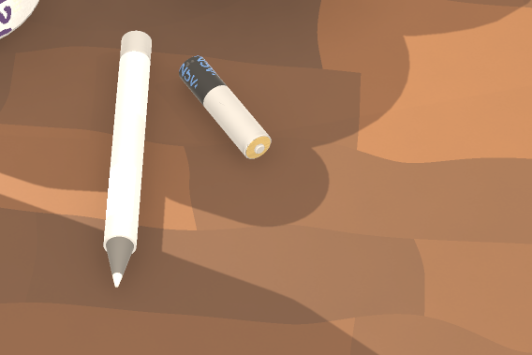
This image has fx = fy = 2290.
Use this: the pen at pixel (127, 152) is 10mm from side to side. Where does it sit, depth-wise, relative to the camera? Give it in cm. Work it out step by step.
Real size = 1.0 cm (from the question)
Edges: (112, 157), (142, 160)
Apparent size = √((142 - 112)² + (160 - 157)²) = 30 px
Distance = focal length × real size / apparent size = 2290 × 1.0 / 30 = 76.3 cm
